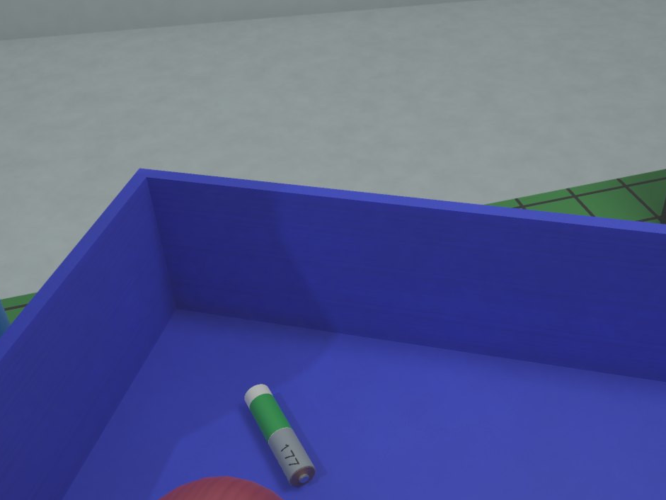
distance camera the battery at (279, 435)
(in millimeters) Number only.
283
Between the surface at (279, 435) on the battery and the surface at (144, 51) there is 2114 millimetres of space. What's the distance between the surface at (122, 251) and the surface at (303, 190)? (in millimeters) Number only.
74
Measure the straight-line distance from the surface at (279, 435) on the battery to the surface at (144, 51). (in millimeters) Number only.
2114
